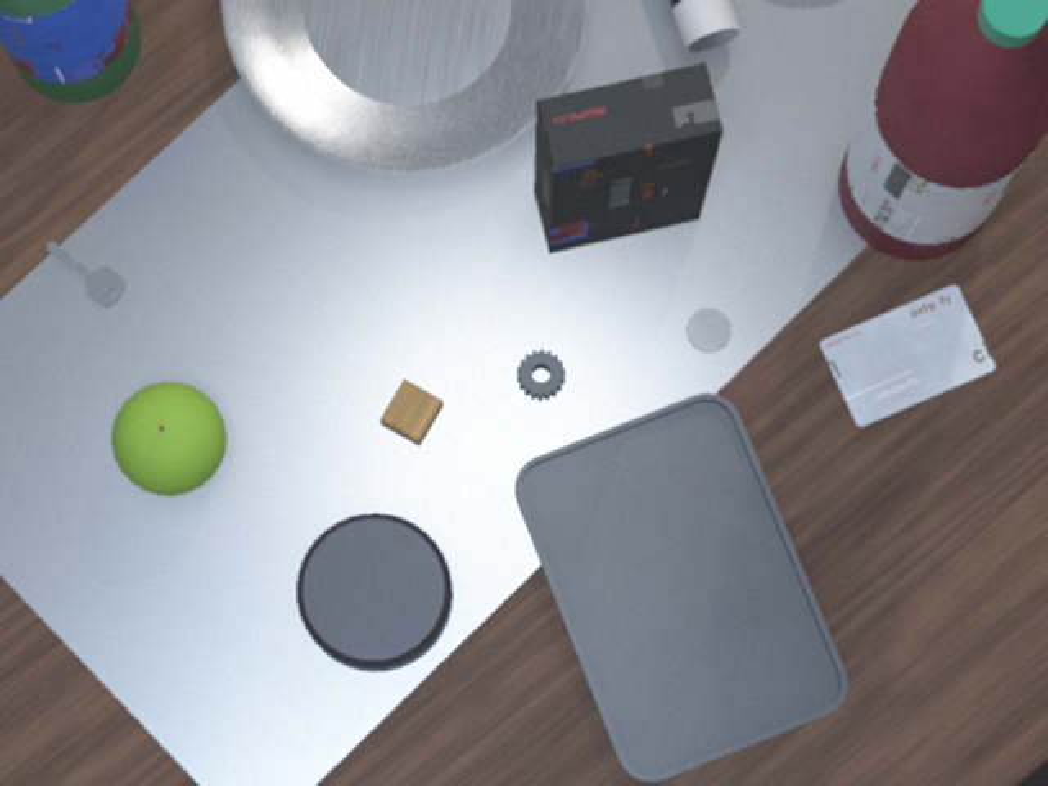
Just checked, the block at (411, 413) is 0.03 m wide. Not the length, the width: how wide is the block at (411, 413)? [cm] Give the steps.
Actual size ≈ 3.0 cm (from the question)
There's nothing to calculate: the width is 3.0 cm.
